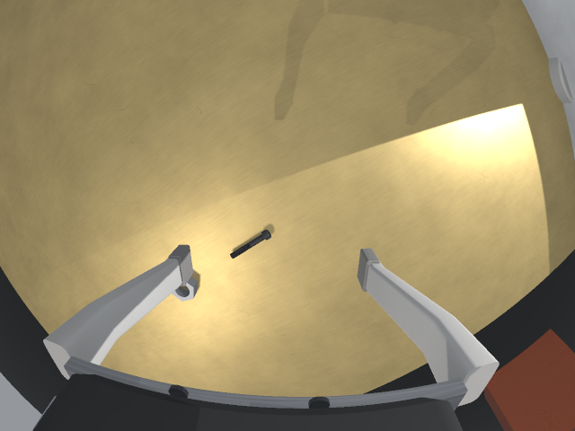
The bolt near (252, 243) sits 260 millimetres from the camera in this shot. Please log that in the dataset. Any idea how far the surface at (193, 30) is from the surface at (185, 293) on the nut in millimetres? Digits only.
269
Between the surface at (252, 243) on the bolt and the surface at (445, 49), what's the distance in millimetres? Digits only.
275
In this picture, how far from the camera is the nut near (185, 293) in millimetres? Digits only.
281
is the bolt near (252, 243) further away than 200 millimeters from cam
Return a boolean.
true
